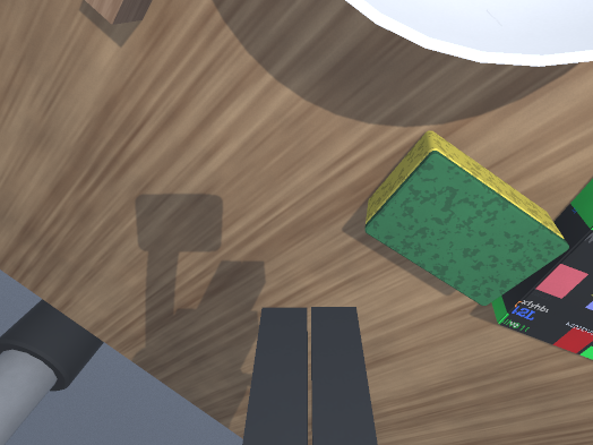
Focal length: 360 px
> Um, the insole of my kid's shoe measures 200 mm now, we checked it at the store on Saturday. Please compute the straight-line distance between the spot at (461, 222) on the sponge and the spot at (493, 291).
51 mm
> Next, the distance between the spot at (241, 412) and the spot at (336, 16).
398 mm
